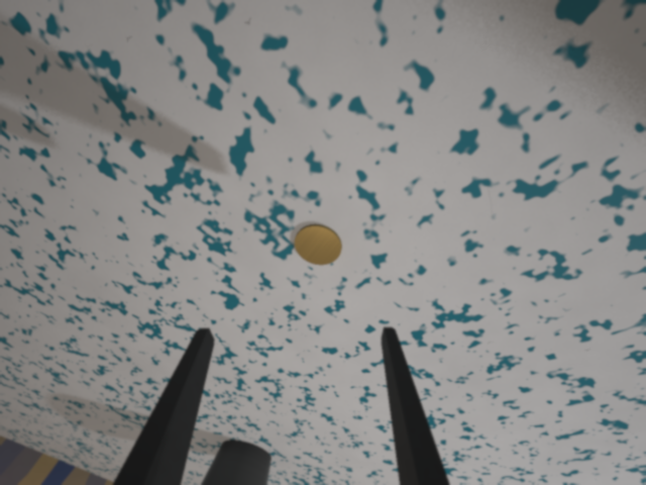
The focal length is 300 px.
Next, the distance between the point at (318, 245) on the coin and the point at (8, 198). 18.7 cm
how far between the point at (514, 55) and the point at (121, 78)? 14.9 cm
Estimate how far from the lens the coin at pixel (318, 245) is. 15.2 cm
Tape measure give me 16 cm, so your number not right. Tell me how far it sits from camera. 16 cm
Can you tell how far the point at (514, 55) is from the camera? 10.2 cm
